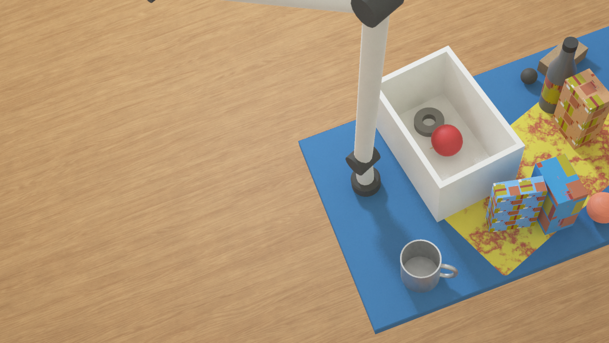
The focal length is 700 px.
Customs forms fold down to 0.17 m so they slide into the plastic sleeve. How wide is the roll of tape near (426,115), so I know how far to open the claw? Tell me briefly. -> 0.08 m wide.
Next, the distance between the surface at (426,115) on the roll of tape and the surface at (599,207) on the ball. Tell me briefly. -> My estimate is 0.44 m.
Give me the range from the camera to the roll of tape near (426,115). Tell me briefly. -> 1.68 m.
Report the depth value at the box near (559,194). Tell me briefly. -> It's roughly 1.39 m from the lens.
